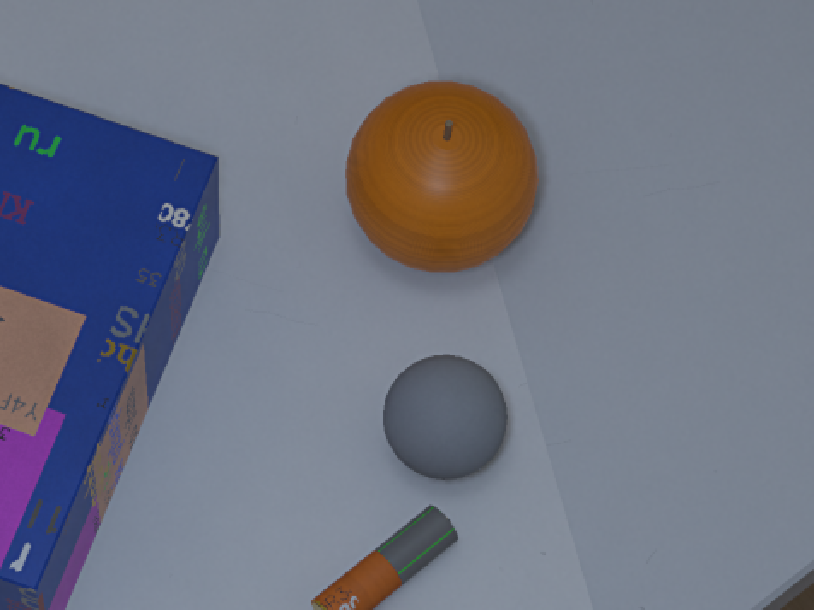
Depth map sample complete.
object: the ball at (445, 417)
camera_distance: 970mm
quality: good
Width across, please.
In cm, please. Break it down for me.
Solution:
Depth = 97.0 cm (as stated)
Edge pixels: (383, 417), (507, 417)
Apparent span = 507 - 383 = 124 px
Focal length ≈ 3060 px
Actual span = depth * apparent span / focal length = 97.0 * 124 / 3060 = 3.9 cm
